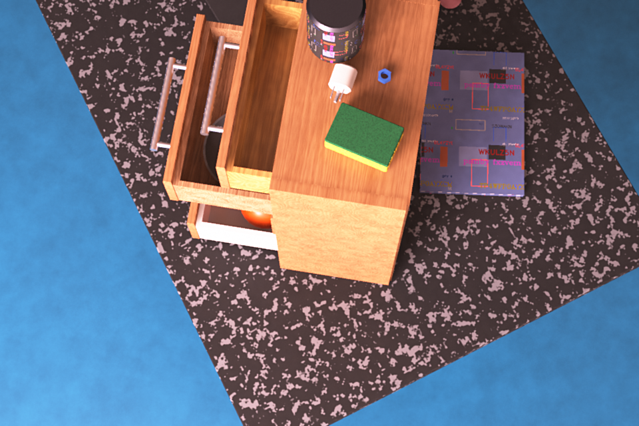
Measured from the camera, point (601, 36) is 2.97 metres away.
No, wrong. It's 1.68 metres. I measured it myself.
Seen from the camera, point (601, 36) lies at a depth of 1.68 metres.
